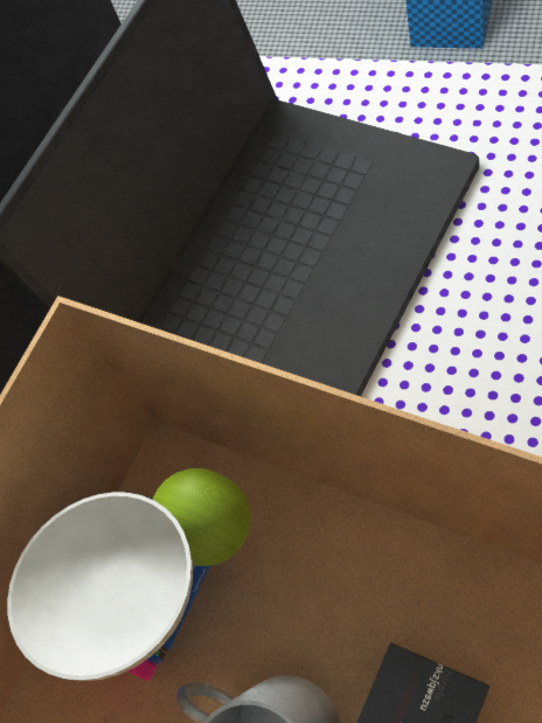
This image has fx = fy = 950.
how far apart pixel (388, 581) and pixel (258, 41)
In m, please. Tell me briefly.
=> The direct distance between pixel (388, 581) and pixel (258, 41) works out to 1.589 m.
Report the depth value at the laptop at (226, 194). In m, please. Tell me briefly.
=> Along the camera's viewing axis, the laptop at (226, 194) is 0.991 m out.
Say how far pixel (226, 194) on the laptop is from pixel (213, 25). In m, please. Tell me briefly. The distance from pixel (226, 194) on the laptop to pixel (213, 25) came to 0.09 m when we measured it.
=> Pixel (226, 194) on the laptop and pixel (213, 25) are 0.09 m apart.
